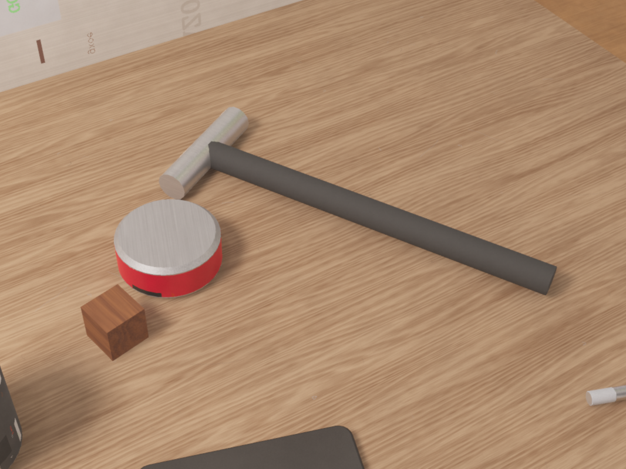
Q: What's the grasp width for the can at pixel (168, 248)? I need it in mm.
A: The width of the can at pixel (168, 248) is 82 millimeters.
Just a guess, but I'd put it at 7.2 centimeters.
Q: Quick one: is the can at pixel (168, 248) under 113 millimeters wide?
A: yep
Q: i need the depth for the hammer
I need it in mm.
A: The hammer has a depth from the camera of 779 millimeters.
